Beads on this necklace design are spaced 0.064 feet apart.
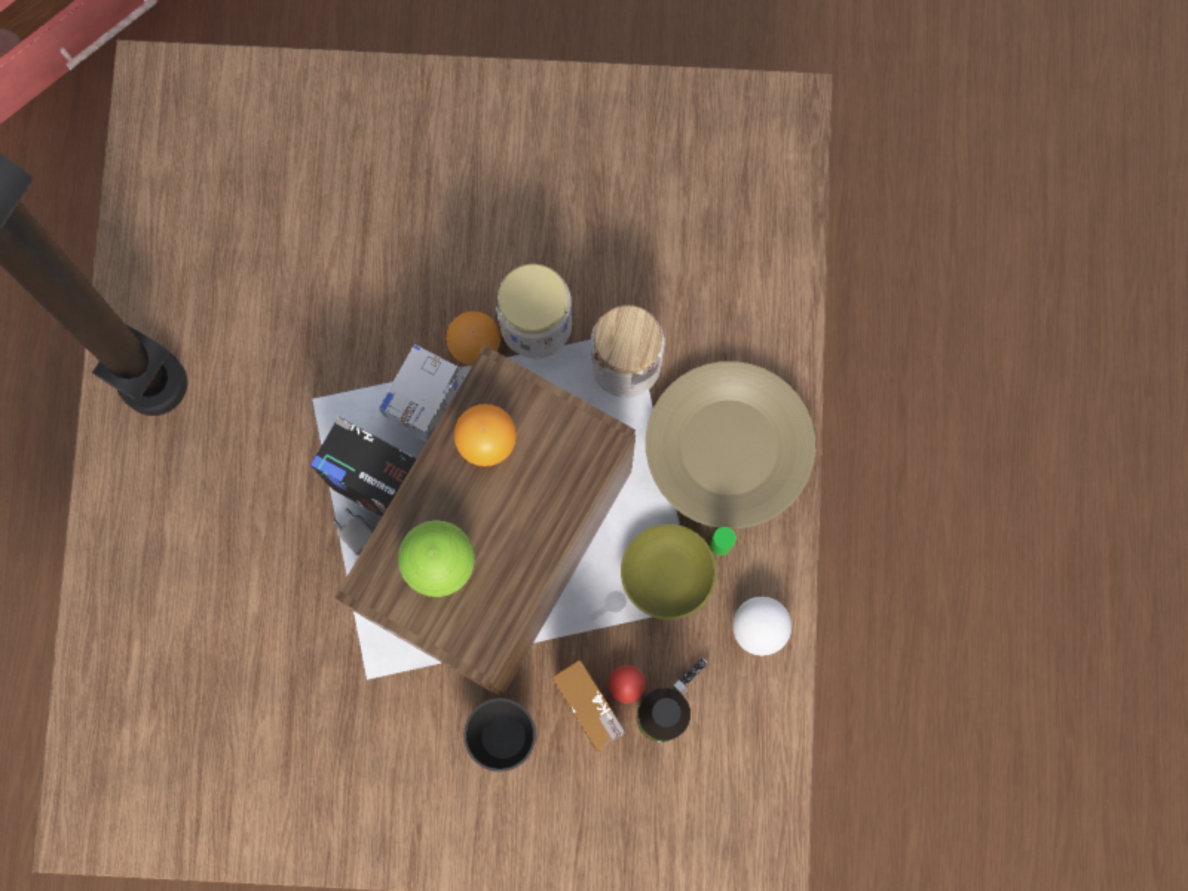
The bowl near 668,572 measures 0.4 feet across.
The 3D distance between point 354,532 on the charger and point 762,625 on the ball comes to 1.6 feet.
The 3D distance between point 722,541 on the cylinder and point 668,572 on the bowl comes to 0.3 feet.
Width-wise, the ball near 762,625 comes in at 0.2 feet.
